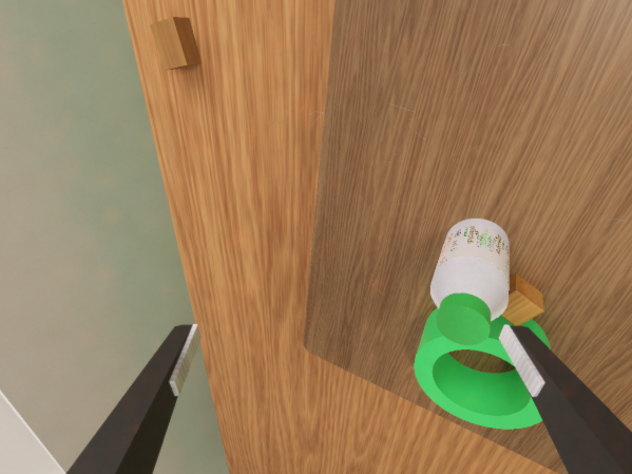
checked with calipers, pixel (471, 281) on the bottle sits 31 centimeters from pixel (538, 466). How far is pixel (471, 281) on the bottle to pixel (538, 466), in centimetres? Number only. 31
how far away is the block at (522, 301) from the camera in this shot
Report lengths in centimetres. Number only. 25.6
